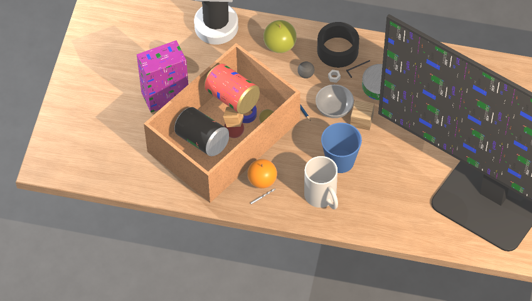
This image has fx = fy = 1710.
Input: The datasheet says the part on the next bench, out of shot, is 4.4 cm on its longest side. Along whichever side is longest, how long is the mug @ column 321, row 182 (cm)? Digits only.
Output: 12
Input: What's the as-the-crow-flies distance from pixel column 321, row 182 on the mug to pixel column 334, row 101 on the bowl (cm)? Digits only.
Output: 22
